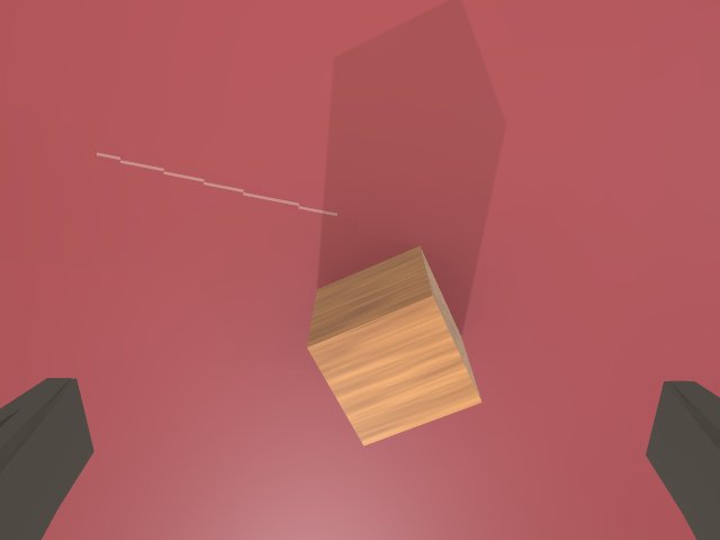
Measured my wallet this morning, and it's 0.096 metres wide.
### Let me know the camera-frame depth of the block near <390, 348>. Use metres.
0.111 metres

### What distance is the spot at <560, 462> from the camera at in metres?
0.155 metres

